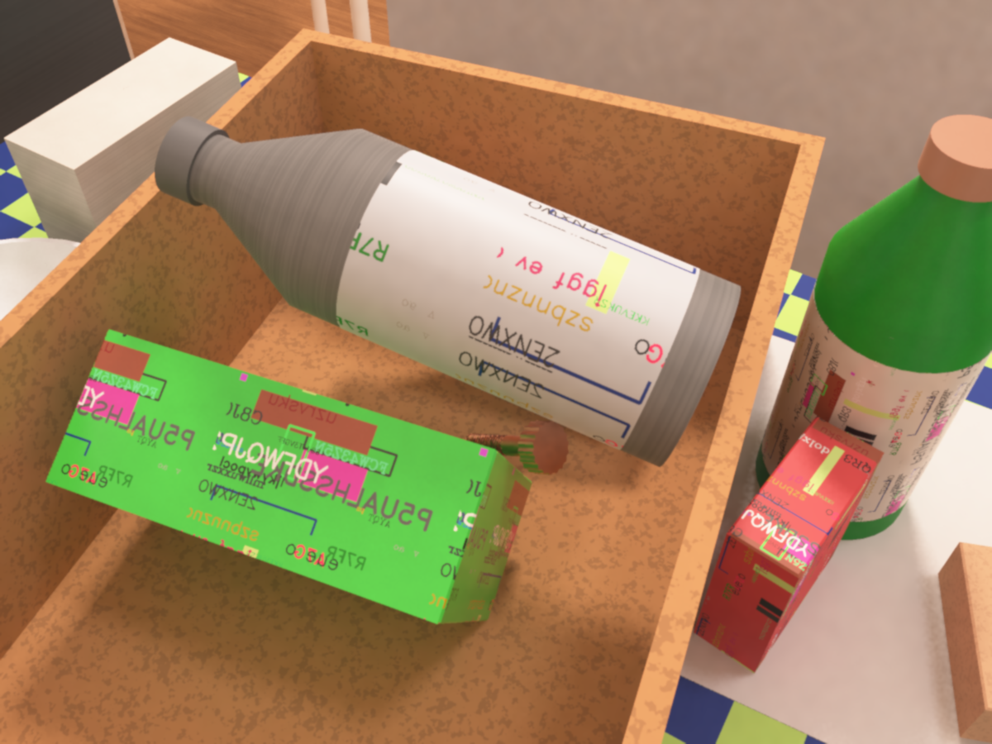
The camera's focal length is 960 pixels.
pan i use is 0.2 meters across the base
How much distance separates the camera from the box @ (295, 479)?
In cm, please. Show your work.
Real size ~ 17.4 cm
Endpoints: (80, 396), (509, 552)
Apparent size = sqrt((509 - 80)**2 + (552 - 396)**2) = 456 px
Depth = focal length * real size / apparent size = 960 * 17.4 / 456 = 36.6 cm
